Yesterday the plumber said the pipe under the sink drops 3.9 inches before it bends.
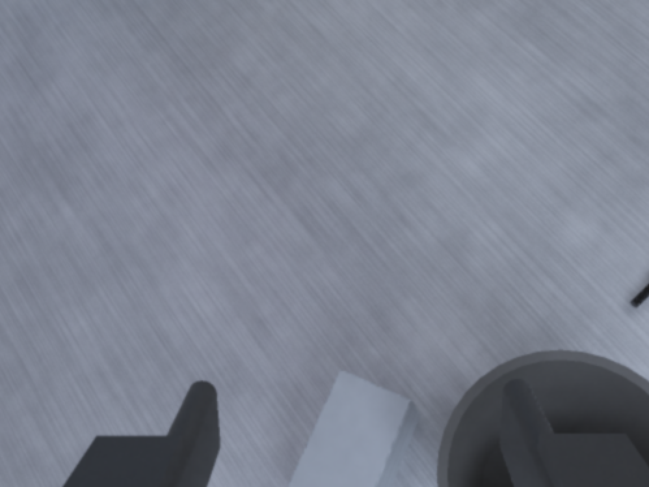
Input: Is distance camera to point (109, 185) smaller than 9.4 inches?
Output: no
